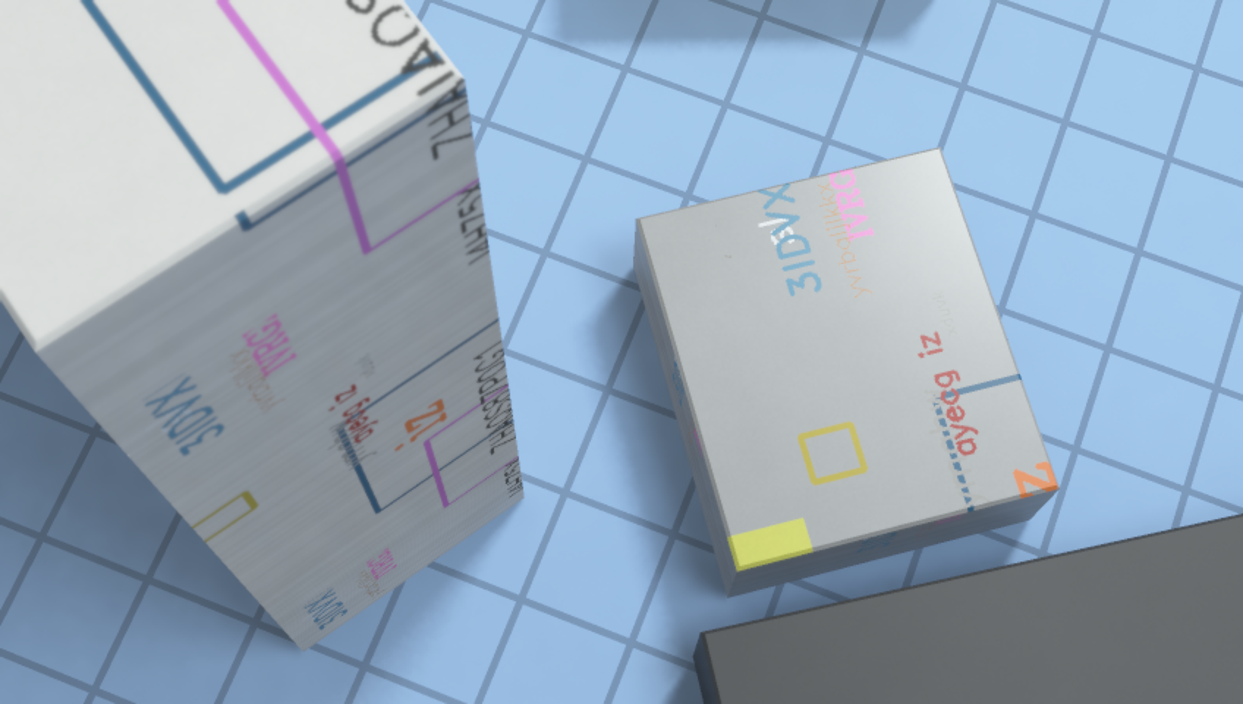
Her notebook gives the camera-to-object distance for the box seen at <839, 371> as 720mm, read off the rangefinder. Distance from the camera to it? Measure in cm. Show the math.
Depth ≈ 72.0 cm (from the question)
So the depth is 72.0 cm.
